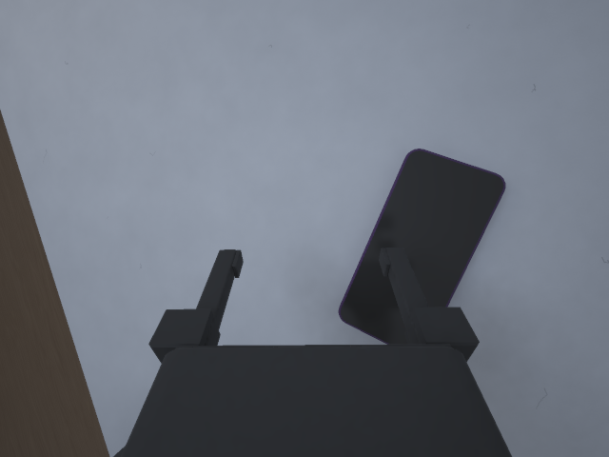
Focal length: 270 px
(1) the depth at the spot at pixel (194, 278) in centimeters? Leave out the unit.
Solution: 26.8
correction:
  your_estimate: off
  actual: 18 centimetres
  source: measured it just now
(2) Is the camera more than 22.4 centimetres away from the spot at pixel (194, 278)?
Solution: Nope.
